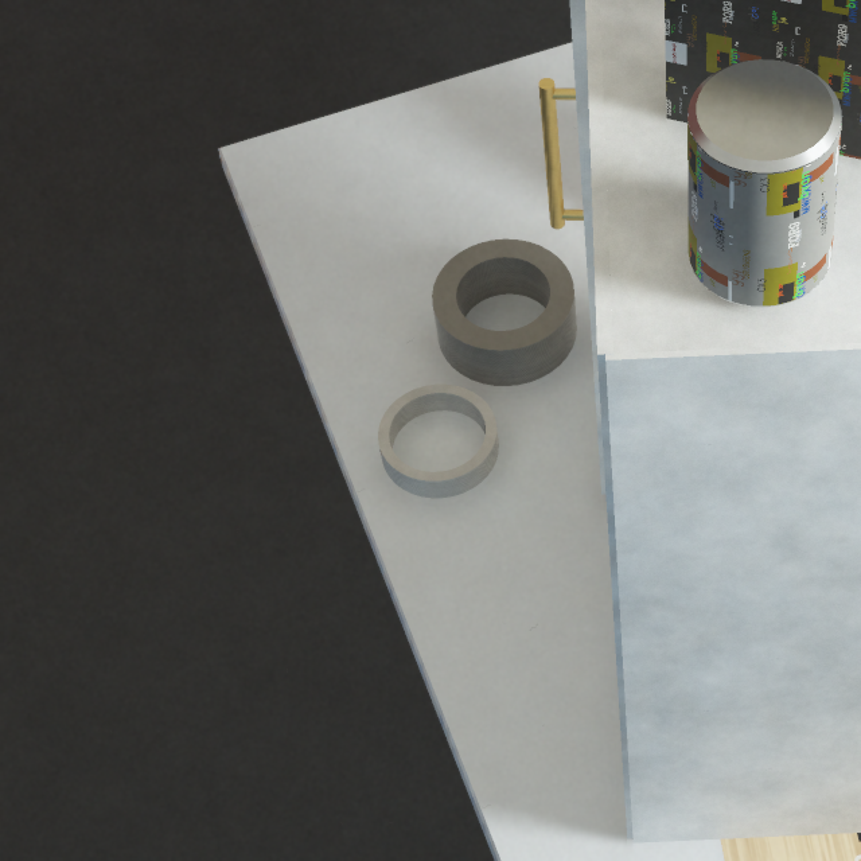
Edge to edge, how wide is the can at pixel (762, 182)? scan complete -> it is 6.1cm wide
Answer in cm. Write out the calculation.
Real size ≈ 6.1 cm (your figure)
There's nothing to calculate: the width is 6.1 cm.
